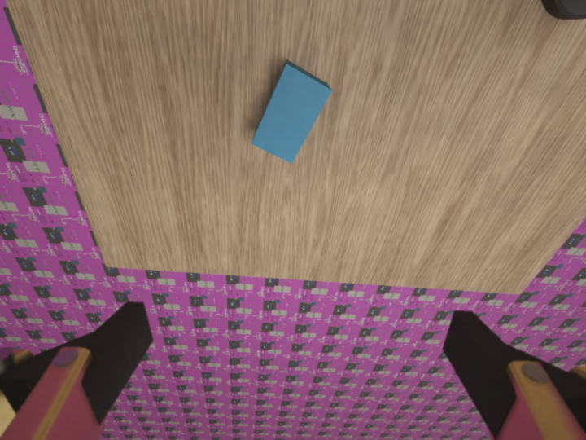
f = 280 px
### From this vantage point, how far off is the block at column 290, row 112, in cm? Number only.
30.5

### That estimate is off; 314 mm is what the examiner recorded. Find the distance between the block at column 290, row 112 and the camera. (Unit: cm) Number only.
31.4

